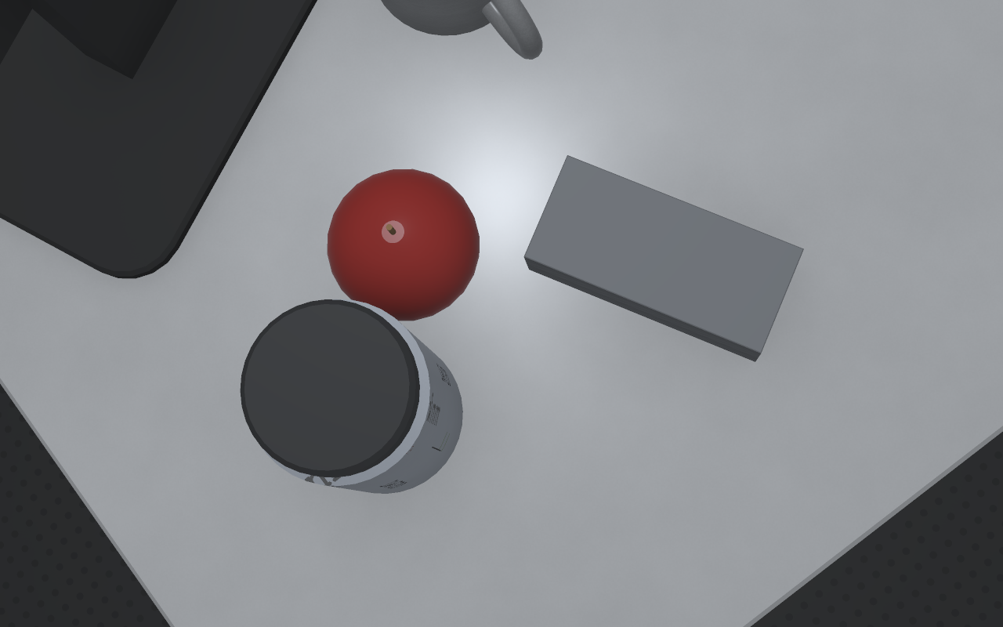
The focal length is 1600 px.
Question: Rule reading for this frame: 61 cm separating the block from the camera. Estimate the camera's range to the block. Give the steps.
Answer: Depth = 61.0 cm (given)
No estimate is needed, so the answer is 61.0 cm.
